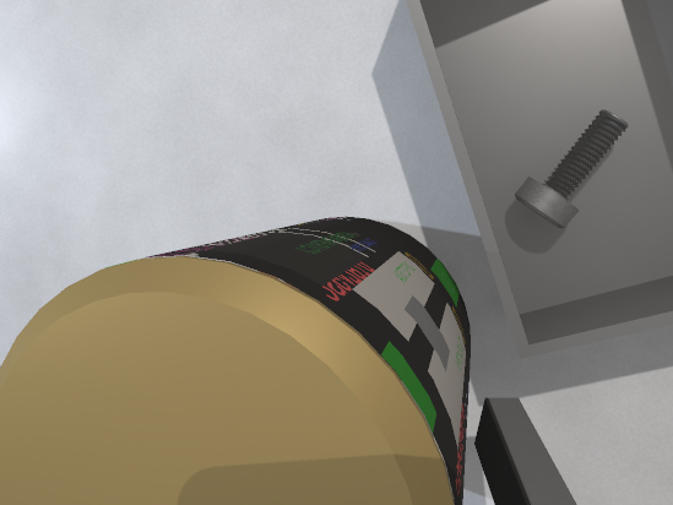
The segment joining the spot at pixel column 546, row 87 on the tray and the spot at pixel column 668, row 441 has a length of 10.3 centimeters.
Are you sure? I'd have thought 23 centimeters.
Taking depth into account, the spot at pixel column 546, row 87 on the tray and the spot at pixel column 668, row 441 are 10.3 centimeters apart.
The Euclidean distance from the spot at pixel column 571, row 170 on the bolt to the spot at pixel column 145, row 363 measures 11.8 centimeters.
